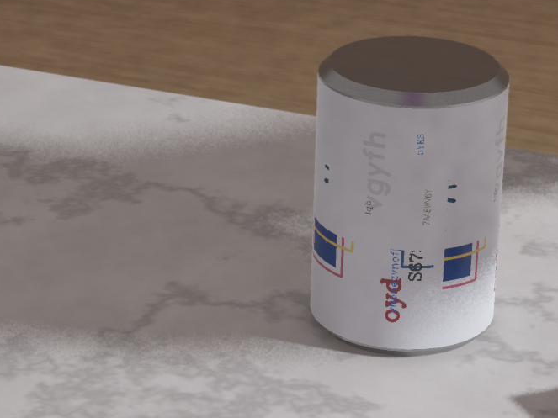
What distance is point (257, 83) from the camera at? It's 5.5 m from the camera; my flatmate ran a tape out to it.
5.5 m
